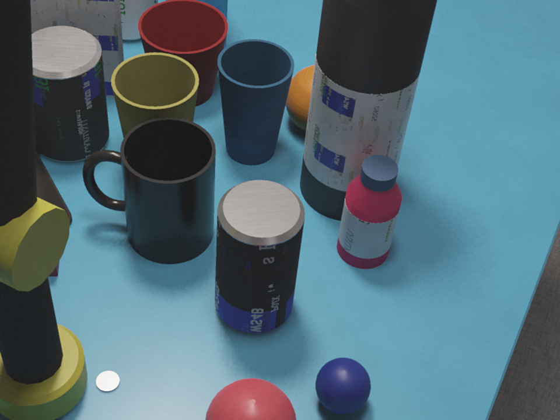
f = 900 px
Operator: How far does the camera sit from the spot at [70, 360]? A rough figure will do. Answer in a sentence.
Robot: The range from the camera to the spot at [70, 360] is 68 cm.
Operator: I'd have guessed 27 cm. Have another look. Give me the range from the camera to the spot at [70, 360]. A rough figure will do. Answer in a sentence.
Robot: Measured from the camera, the spot at [70, 360] is 68 cm away.
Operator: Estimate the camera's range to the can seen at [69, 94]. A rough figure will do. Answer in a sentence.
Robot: The can seen at [69, 94] sits 80 cm from the camera.
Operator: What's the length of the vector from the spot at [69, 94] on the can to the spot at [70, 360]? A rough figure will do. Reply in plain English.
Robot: Straight-line distance, the spot at [69, 94] on the can to the spot at [70, 360]: 25 cm.
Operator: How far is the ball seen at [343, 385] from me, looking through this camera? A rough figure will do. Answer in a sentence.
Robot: The camera depth at the ball seen at [343, 385] is 67 cm.
